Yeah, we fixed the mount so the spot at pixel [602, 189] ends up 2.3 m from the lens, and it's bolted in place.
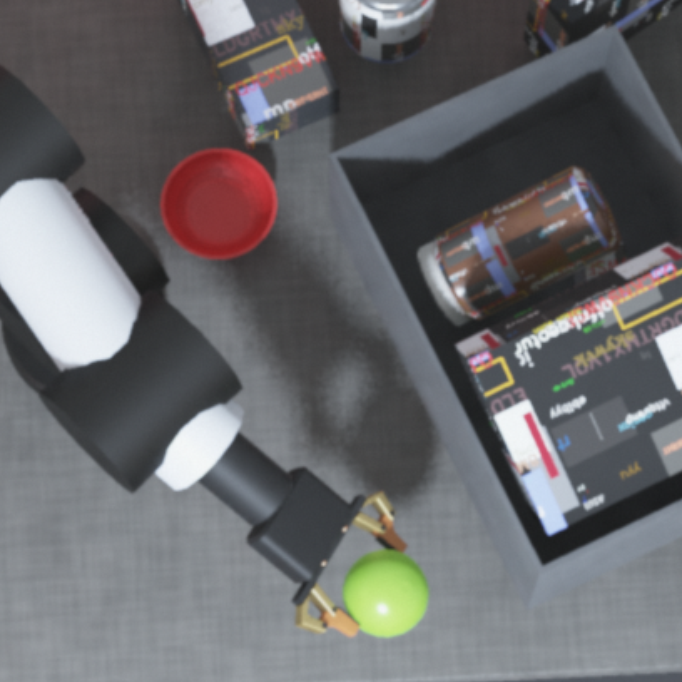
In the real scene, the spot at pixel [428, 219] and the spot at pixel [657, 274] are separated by 0.27 m, point to point.
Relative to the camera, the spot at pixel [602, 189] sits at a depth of 2.3 m.
